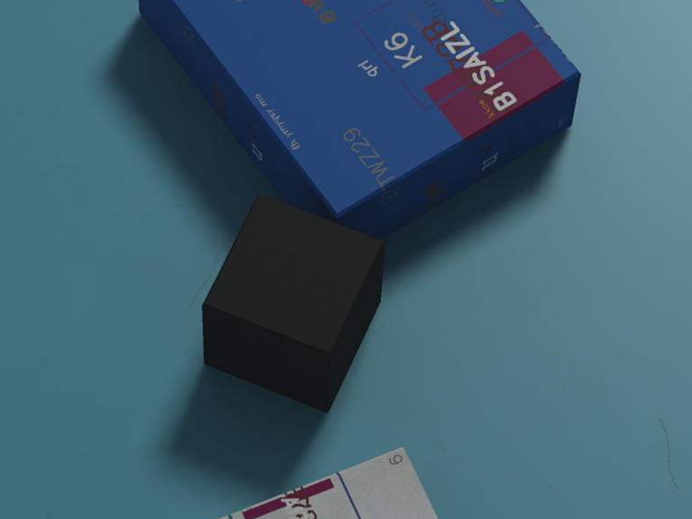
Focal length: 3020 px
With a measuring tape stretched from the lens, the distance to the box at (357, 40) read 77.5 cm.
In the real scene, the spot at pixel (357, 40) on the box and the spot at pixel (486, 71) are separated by 3.4 cm, point to point.
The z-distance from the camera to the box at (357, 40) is 77.5 cm.
